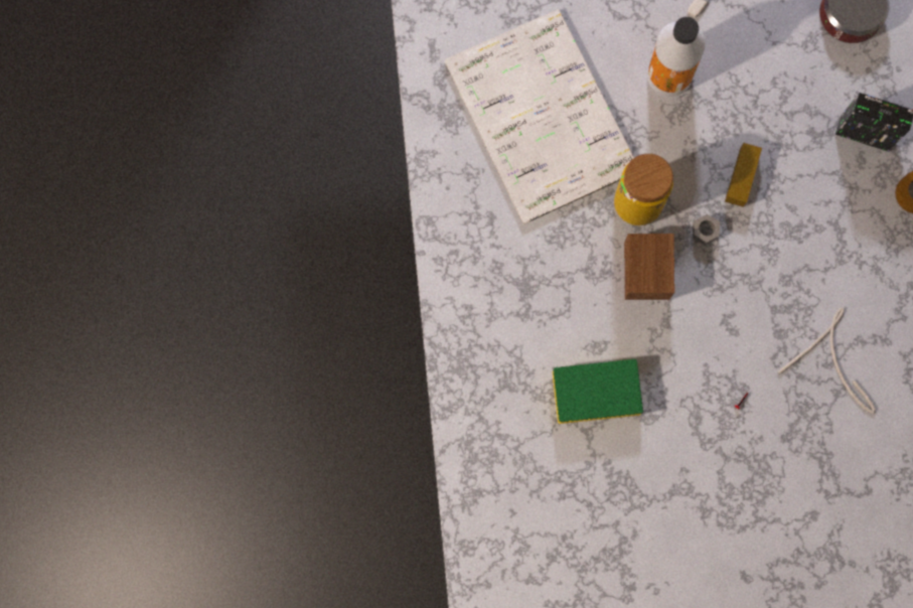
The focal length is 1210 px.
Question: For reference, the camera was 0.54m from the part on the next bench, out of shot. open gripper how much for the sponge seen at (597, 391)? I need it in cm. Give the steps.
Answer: Distance from the camera ~ 149.5 cm
Endpoints: (594, 364), (600, 419)
Span in the image = sqrt((600 - 594)**2 + (419 - 364)**2) = 55 px
Physical span = distance from the camera * span in the image / focal length = 149.5 * 55 / 1210 = 6.8 cm
